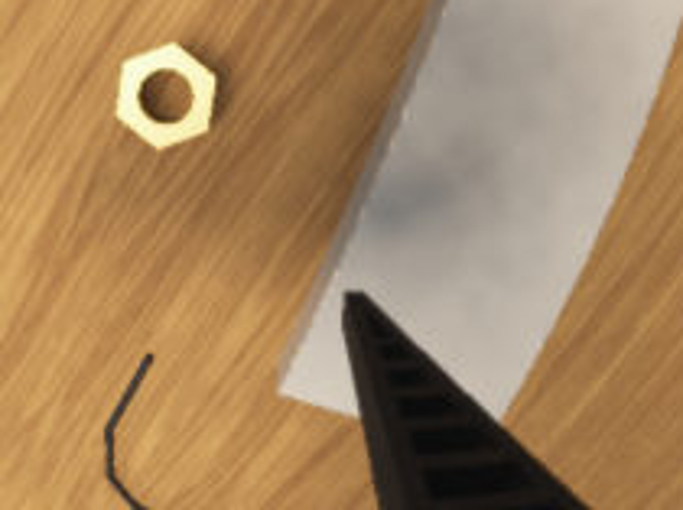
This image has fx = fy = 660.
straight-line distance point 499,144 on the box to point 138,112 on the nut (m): 0.1
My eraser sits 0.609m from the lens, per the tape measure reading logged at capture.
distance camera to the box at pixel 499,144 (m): 0.177
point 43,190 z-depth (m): 0.188
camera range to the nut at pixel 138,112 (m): 0.171
